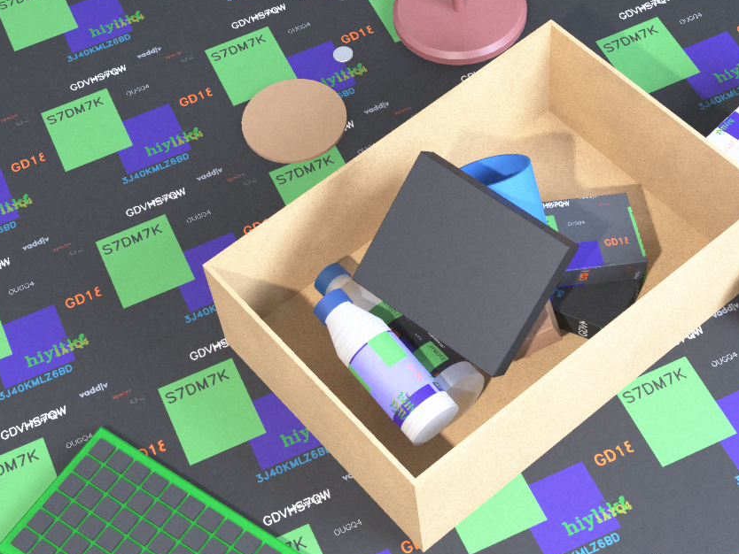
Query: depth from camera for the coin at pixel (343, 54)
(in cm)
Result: 146.4 centimetres
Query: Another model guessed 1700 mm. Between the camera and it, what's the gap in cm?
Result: 146.4 centimetres
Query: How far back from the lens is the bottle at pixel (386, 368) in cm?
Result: 115.3 centimetres
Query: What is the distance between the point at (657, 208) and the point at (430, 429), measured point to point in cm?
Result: 32.8 centimetres
